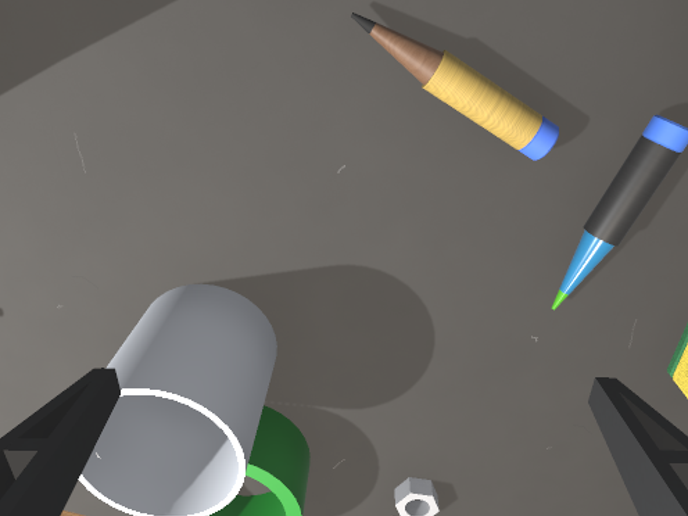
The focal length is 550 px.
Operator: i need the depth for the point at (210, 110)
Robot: Maybe 26.5 cm.
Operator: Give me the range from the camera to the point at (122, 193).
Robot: The camera is 28.5 cm from the point at (122, 193).
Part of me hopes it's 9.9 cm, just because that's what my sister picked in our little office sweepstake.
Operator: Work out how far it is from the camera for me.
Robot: Around 28.5 cm.
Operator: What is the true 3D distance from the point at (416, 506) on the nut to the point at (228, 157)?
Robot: I get 25.8 cm.
